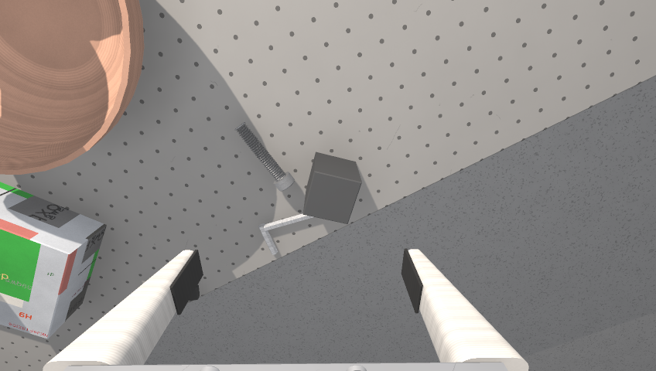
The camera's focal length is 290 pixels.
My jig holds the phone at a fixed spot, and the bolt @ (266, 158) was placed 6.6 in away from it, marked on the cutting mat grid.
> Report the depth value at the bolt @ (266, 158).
That's 6.6 in.
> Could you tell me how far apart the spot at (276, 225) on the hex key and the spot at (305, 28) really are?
I get 4.7 in.
